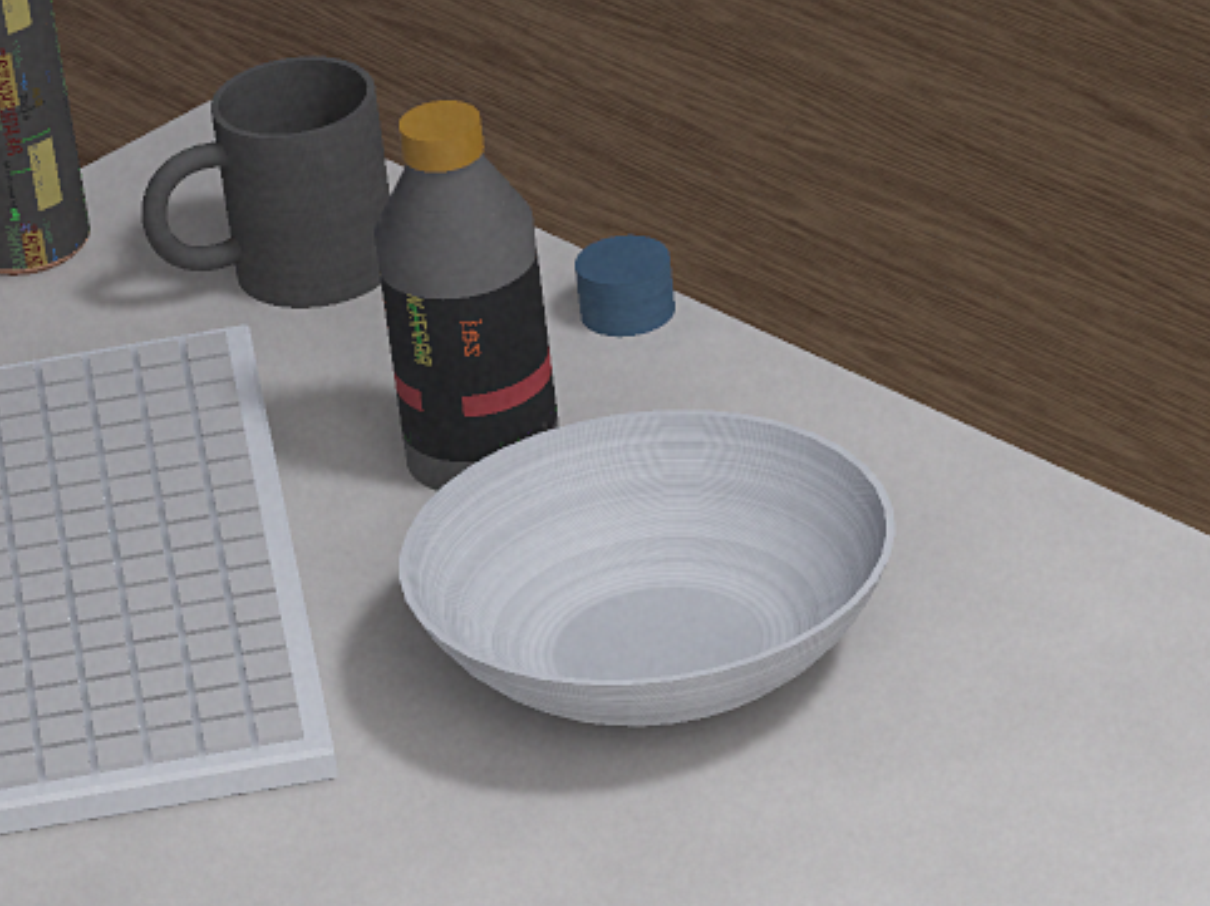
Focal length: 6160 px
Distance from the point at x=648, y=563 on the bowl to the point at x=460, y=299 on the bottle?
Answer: 0.12 m.
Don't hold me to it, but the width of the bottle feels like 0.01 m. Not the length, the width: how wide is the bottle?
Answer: 0.06 m.
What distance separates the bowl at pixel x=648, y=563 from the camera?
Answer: 2.24 m.
